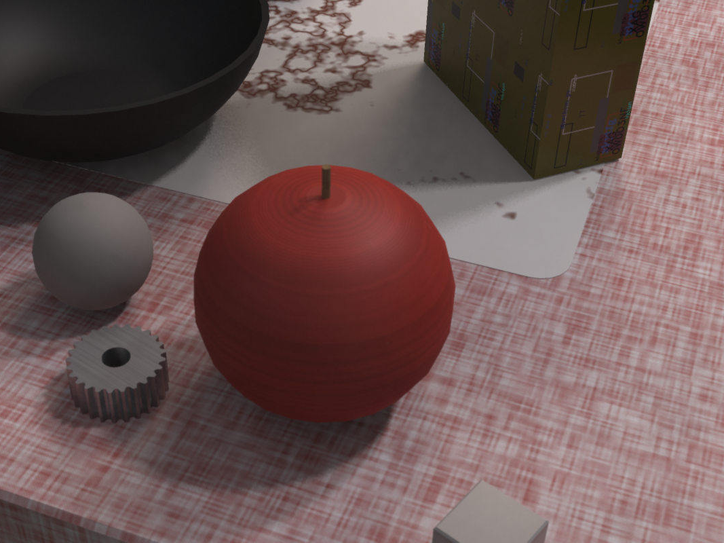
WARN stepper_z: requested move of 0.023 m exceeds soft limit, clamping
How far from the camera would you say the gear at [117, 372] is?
Approximately 0.359 m.
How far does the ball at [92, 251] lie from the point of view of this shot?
It's about 0.374 m away.
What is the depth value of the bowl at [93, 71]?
Looks like 0.513 m.
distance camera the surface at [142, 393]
Roughly 0.359 m from the viewpoint.
